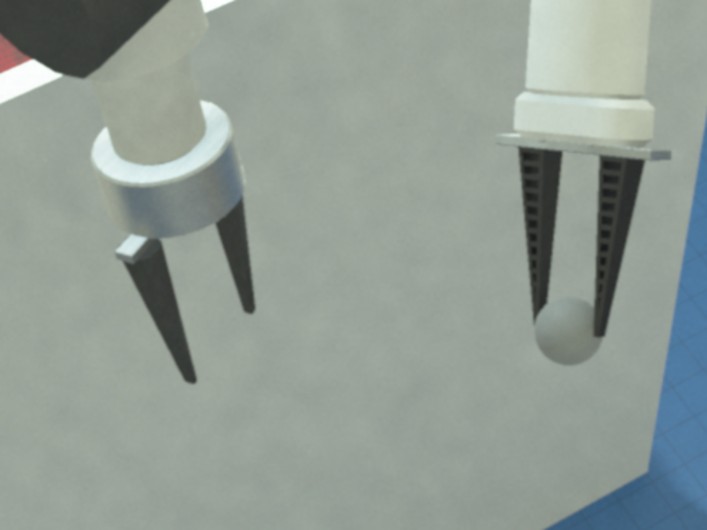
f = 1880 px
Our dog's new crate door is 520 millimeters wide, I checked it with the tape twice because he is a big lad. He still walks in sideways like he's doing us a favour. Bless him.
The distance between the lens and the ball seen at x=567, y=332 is 1062 millimeters.
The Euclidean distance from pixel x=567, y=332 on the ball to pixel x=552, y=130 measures 114 millimeters.
